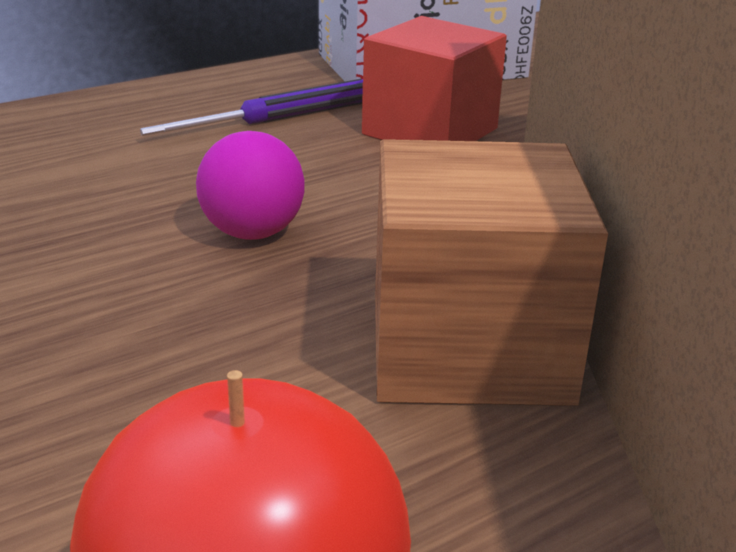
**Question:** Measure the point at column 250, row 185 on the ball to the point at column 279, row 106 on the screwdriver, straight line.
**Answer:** 5 inches.

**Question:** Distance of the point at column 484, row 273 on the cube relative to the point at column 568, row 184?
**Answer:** 1.5 inches.

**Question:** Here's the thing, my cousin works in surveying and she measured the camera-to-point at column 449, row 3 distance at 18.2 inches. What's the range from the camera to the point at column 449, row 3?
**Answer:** 18.2 inches.

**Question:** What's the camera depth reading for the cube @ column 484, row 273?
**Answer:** 9.4 inches.

